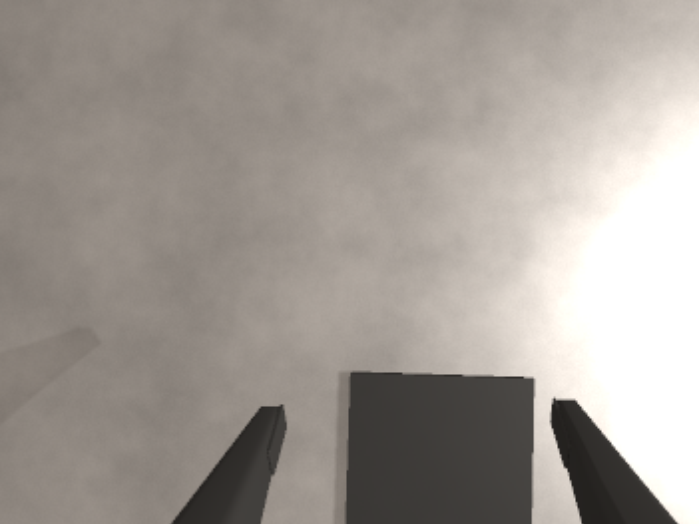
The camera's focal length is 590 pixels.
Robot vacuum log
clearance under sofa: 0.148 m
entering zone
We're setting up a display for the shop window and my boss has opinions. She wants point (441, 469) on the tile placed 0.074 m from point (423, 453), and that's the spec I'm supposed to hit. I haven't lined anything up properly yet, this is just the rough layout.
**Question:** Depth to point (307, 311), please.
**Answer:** 0.343 m

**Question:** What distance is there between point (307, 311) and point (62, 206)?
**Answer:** 0.159 m

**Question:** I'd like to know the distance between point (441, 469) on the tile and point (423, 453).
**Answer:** 0.013 m

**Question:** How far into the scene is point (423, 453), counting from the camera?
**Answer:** 0.319 m

